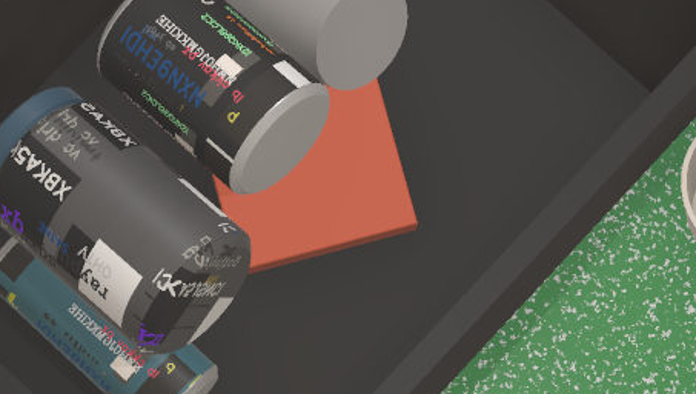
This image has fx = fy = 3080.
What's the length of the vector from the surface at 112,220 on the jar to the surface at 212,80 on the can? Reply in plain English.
roughly 0.09 metres

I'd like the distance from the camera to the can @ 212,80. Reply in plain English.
Somewhere near 1.61 metres.

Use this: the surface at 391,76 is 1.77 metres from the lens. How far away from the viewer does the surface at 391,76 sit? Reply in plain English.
The camera is 1.77 metres from the surface at 391,76.

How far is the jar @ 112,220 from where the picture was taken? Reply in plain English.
It's 1.61 metres away.

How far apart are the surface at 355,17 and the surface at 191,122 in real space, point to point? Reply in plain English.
0.11 metres

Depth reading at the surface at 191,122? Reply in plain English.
It's 1.62 metres away.

